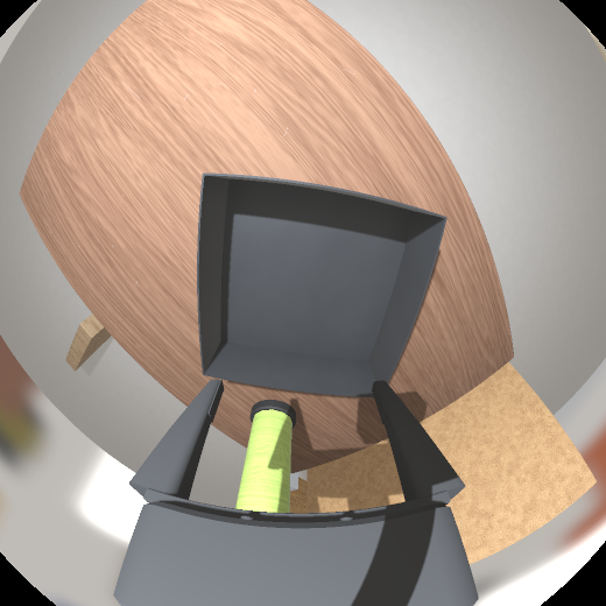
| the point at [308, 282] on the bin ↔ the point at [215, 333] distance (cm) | 15.1 |
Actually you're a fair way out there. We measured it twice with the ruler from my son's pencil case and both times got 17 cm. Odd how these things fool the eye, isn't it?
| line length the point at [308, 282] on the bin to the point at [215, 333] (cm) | 17 |
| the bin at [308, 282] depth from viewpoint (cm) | 37.1 |
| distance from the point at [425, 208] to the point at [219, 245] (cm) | 31.2 |
